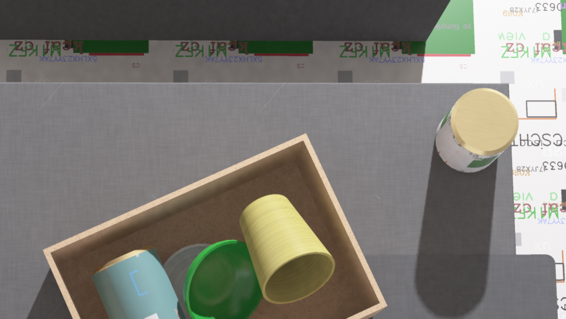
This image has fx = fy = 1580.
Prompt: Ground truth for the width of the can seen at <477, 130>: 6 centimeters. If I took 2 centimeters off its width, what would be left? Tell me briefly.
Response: It works out to 4 centimeters.

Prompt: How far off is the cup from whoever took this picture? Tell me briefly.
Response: Depth: 136 centimeters.

